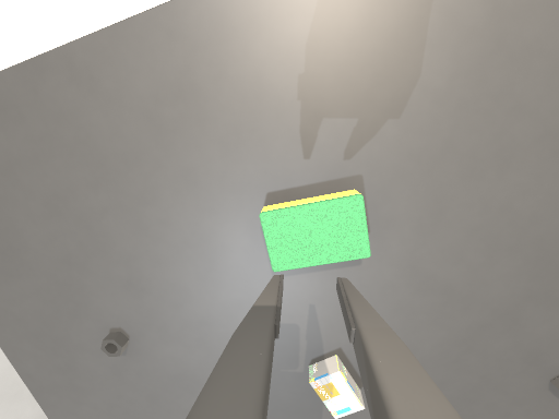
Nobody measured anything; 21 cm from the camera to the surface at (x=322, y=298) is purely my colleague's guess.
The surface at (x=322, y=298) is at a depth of 28 cm.
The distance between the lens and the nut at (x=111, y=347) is 31 cm.
